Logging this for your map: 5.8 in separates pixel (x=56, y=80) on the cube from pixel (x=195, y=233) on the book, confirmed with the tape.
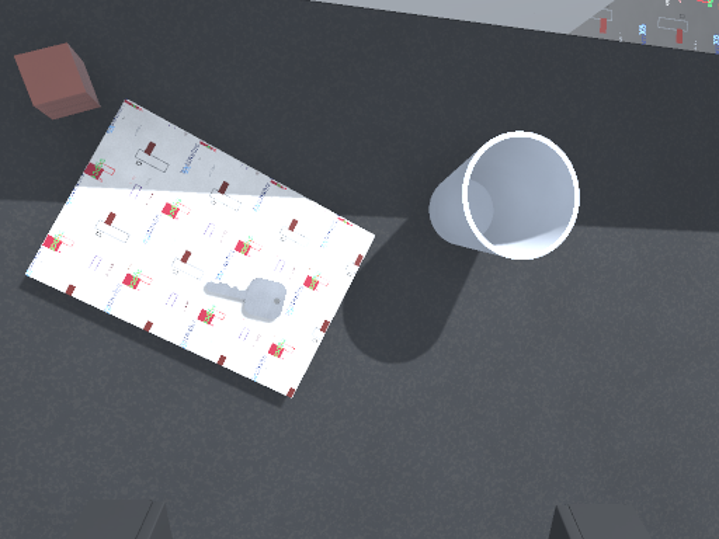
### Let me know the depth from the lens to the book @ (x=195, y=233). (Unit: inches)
16.6 in

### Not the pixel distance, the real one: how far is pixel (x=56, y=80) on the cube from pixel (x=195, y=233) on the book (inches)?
5.8 in

